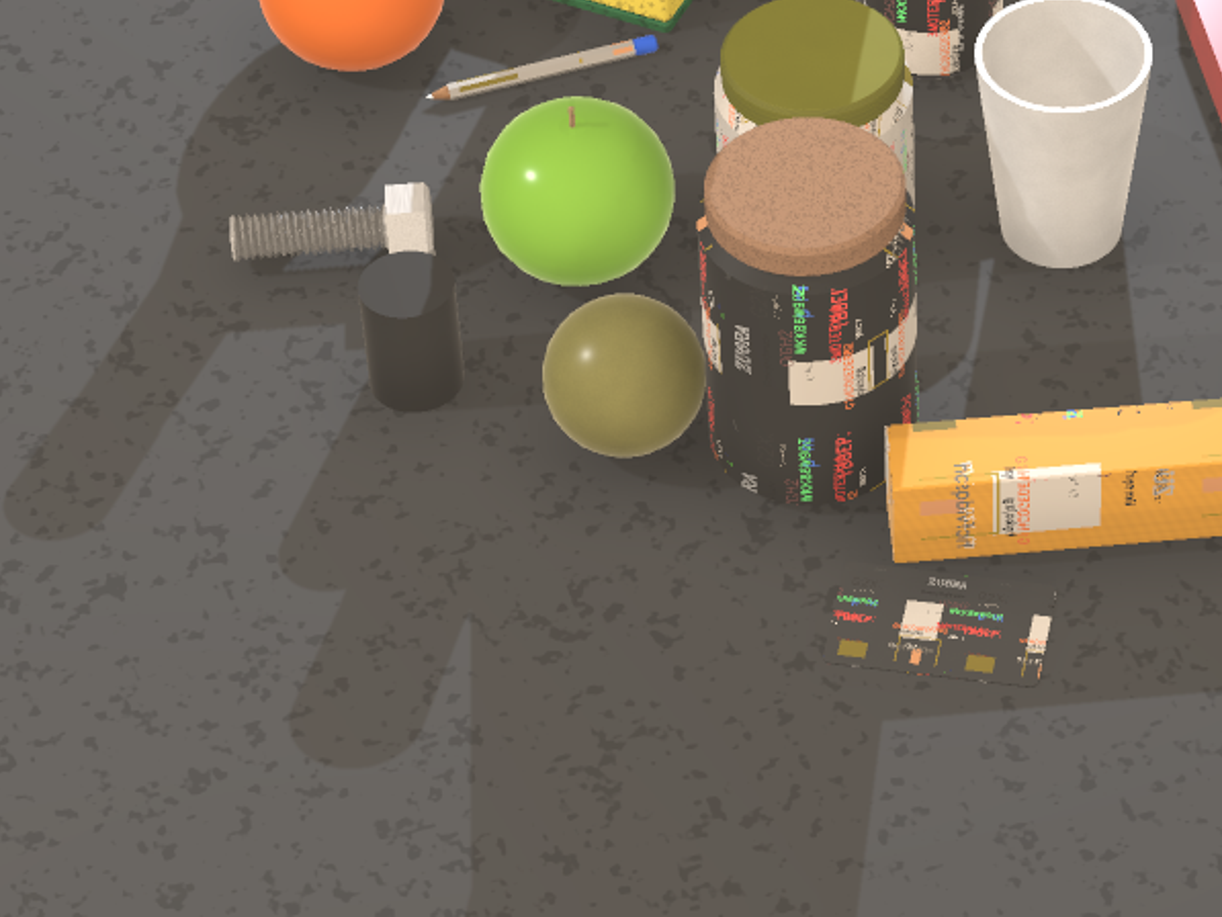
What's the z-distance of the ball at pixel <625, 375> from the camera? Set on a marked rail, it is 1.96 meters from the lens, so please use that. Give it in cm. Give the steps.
Depth = 196.0 cm (your figure)
Answer: 196.0 cm
